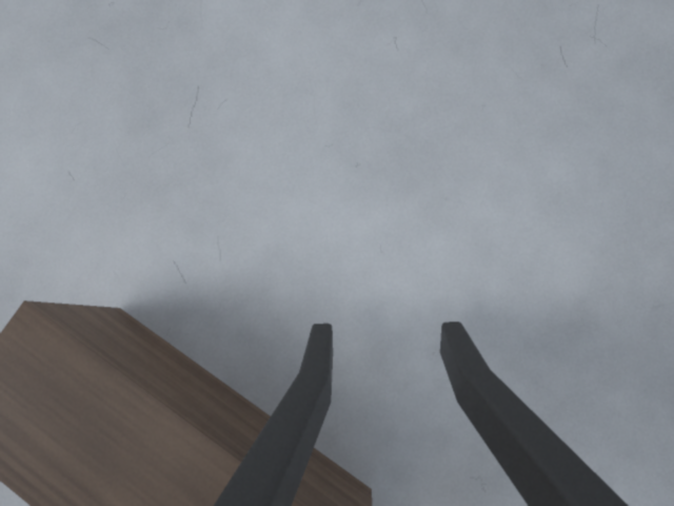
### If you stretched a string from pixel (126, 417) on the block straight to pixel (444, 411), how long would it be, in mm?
108mm.

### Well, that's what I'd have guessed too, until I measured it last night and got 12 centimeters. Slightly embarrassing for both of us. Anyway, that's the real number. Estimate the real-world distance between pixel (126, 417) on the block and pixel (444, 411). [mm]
120mm.

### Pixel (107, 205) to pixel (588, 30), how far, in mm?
235mm.

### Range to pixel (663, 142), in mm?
201mm.

